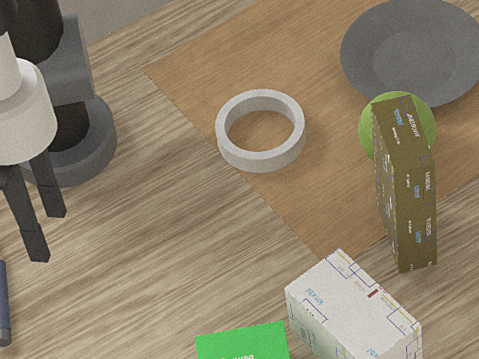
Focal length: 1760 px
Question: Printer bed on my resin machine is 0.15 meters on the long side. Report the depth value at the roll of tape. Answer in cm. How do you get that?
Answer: Physical size ~ 9.3 cm
Endpoints: (217, 137), (304, 124)
Apparent size = sqrt((304 - 217)**2 + (137 - 124)**2) = 88 px
Depth = focal length * physical size / apparent size = 1760 * 9.3 / 88 = 186.0 cm
